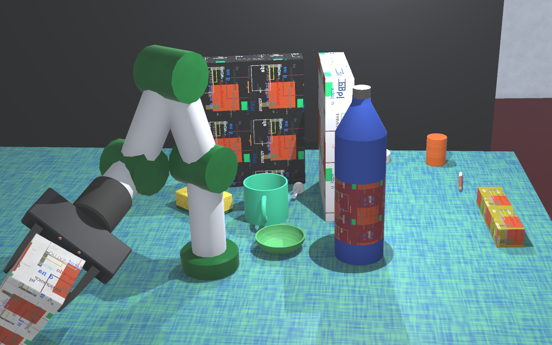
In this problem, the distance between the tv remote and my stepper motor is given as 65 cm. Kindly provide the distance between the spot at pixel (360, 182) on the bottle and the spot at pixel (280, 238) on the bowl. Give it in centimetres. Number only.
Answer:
22.8
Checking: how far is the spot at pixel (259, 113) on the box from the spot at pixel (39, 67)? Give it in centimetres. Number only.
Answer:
91.7
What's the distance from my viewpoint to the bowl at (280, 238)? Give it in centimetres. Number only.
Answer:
138.1
